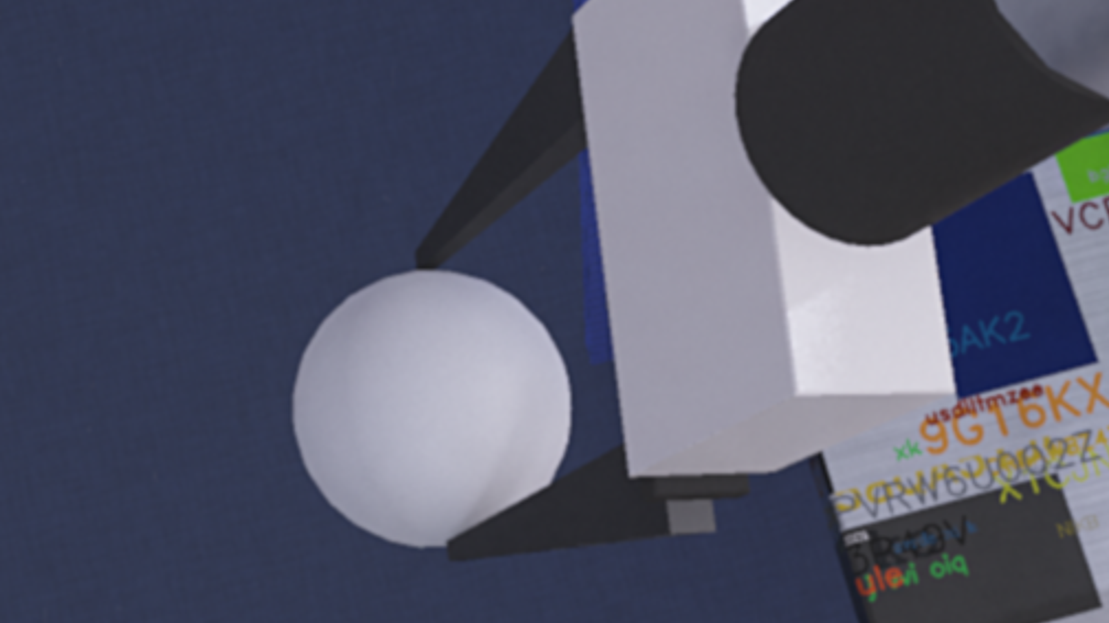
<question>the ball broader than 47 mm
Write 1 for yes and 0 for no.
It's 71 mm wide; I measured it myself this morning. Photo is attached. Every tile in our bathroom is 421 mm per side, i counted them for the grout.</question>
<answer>1.</answer>
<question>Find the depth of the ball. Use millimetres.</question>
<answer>526</answer>
